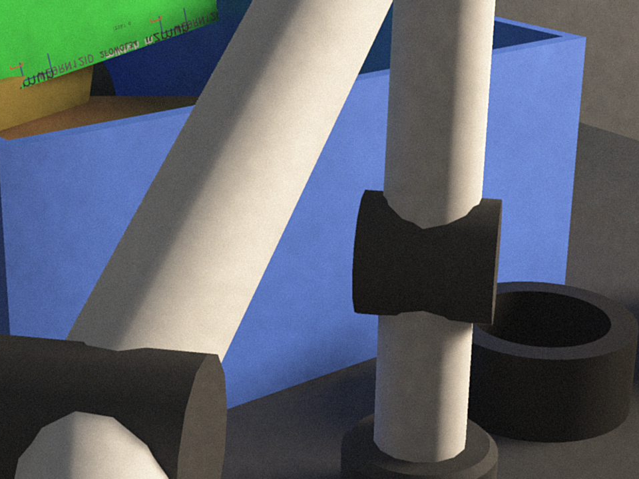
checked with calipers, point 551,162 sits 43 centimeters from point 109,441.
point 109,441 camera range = 26.5 centimeters
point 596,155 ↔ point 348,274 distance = 244.9 centimeters
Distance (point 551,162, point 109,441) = 43 centimeters
